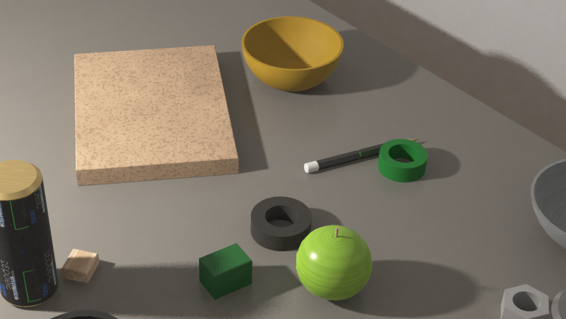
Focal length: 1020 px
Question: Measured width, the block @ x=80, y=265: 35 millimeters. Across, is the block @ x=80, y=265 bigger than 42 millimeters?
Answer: Nope

